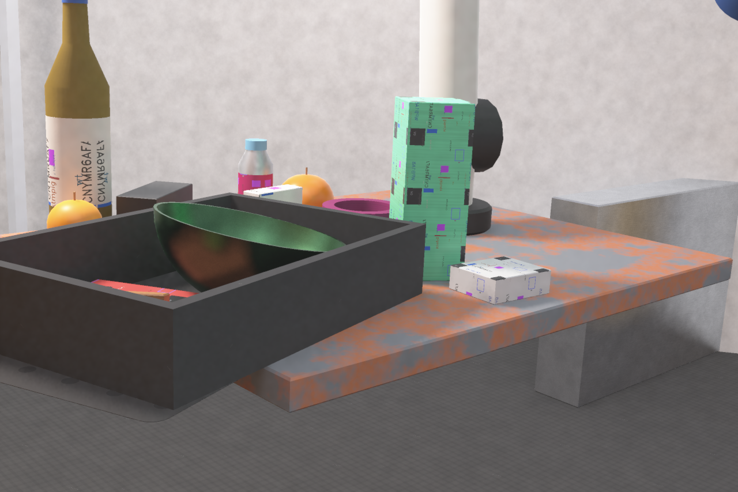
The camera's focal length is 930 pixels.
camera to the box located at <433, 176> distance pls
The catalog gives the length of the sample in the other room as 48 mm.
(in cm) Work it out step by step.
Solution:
Real size ≈ 20.1 cm
Edges: (426, 281), (435, 97)
Apparent size = √((435 − 426)² + (281 − 97)²) = 184 px
Distance from the camera = focal length × real size ÷ apparent size = 930 × 20.1 ÷ 184 = 101.6 cm
